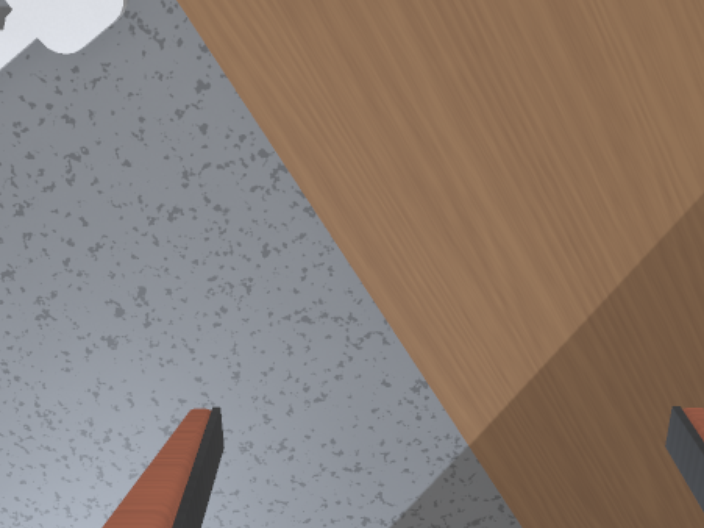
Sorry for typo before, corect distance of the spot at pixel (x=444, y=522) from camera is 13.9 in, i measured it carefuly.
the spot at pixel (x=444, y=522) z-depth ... 13.9 in
